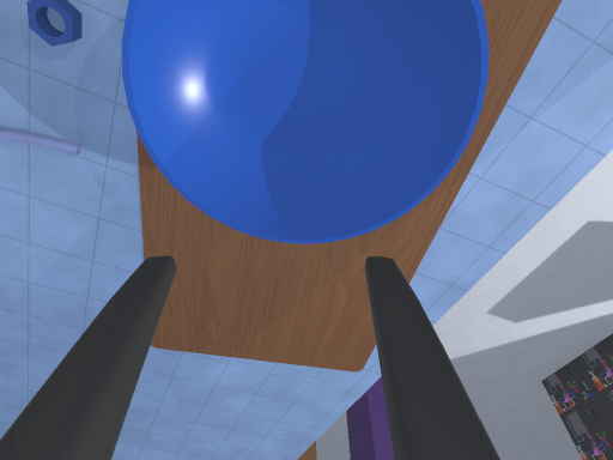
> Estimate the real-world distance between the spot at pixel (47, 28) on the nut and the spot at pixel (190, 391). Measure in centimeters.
34 cm.
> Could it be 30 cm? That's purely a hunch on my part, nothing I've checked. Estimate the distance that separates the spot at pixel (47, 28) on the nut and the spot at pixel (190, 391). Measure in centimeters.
34 cm.
